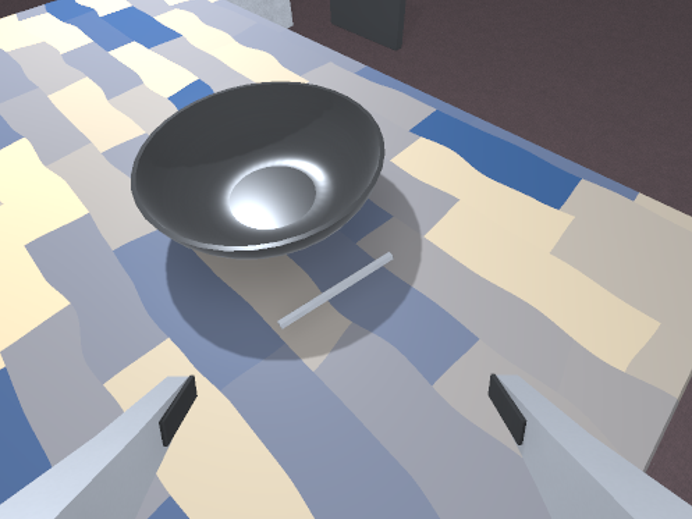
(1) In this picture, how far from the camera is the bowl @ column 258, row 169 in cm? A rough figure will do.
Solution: 28 cm
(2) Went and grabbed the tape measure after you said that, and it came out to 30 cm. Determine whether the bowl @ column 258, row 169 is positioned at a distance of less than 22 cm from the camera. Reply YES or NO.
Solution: NO
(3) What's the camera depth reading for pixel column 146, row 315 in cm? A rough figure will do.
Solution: 23 cm
